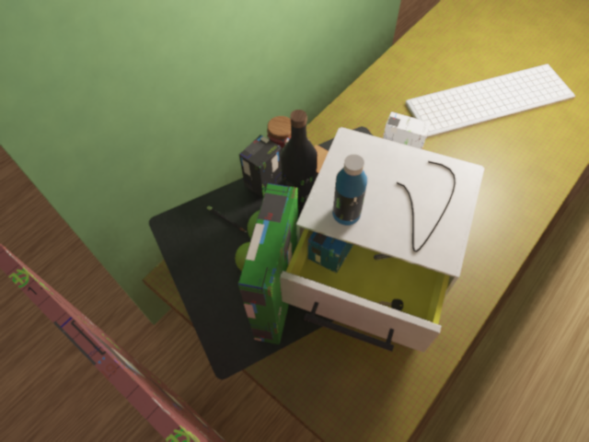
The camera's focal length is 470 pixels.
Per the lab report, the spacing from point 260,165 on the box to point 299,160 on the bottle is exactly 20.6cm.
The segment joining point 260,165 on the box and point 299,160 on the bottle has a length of 20.6cm.
